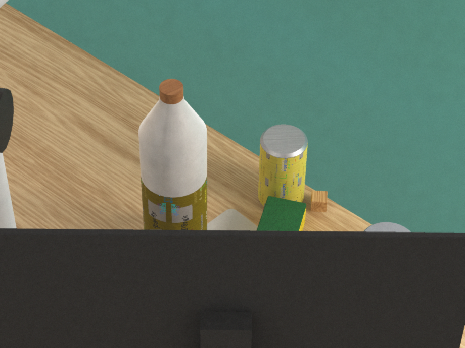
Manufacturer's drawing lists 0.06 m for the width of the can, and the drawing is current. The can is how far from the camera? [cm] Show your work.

Physical span = 6.0 cm, as given
Edges: (259, 165), (305, 166)
Apparent span = √((305 − 259)² + (166 − 165)²) = 46 px
Focal length ≈ 1310 px
Distance = focal length × physical span ÷ apparent span = 1310 × 6.0 ÷ 46 = 170.9 cm
